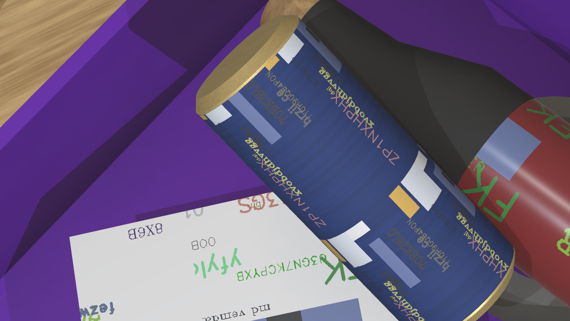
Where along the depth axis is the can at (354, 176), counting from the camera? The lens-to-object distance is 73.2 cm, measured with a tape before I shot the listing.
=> 73.2 cm
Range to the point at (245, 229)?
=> 82.3 cm
